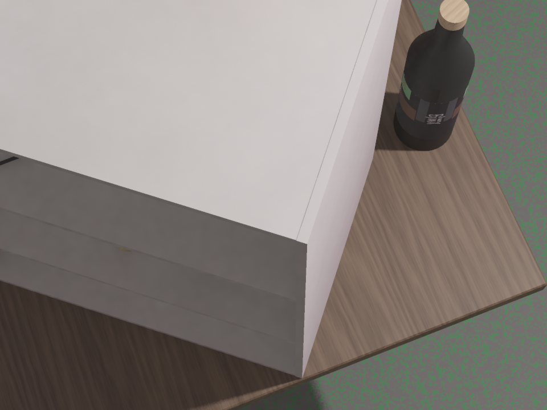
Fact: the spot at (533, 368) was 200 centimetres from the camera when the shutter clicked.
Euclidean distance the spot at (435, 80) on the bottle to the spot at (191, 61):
45 centimetres
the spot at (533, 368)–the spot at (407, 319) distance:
70.7 centimetres
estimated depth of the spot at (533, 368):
200 centimetres
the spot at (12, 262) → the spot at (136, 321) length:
17.1 centimetres
